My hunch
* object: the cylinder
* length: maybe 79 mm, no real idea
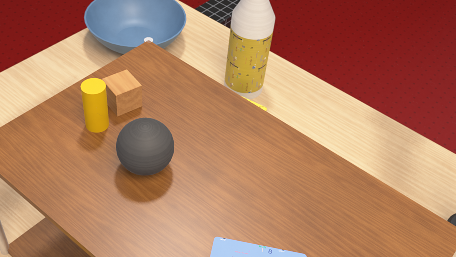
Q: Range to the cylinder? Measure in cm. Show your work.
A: Actual size ~ 5.9 cm
Edge pixels: (92, 78), (97, 132)
Size in the image = sqrt((97 - 92)**2 + (132 - 78)**2) = 54 px
Focal length ~ 550 px
Depth = focal length * actual size / size in the image = 550 * 5.9 / 54 = 60.1 cm
